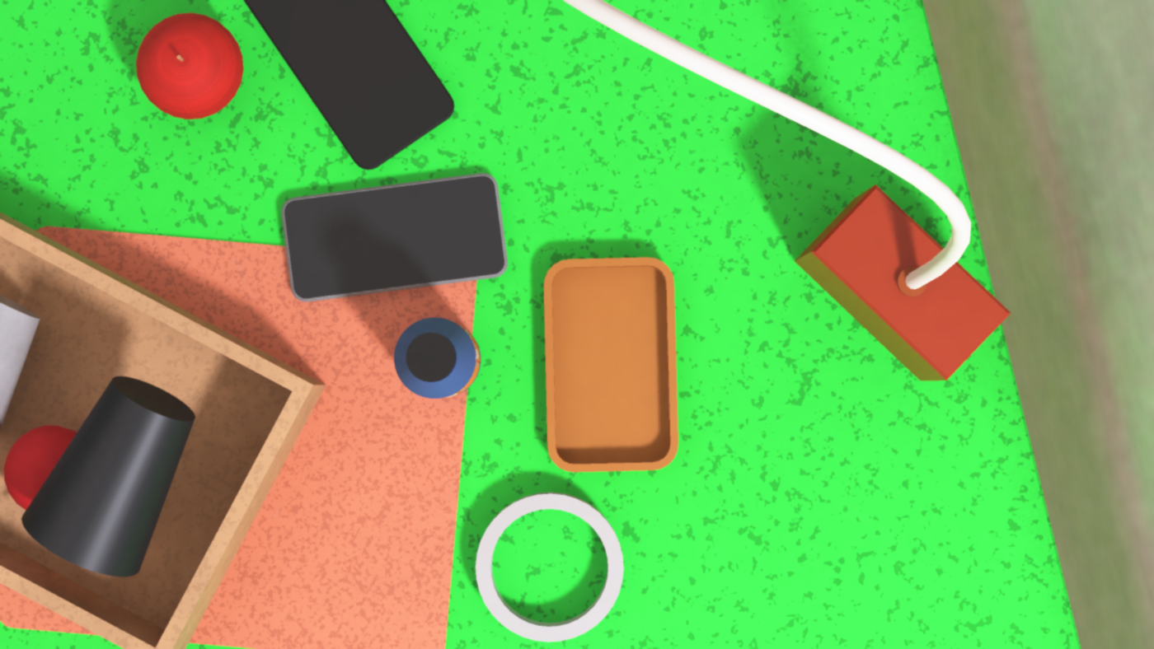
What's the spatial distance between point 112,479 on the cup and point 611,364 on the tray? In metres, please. Around 0.33 m, point to point.
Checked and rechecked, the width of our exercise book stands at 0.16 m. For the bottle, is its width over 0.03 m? Yes.
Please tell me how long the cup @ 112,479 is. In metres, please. Probably 0.12 m.
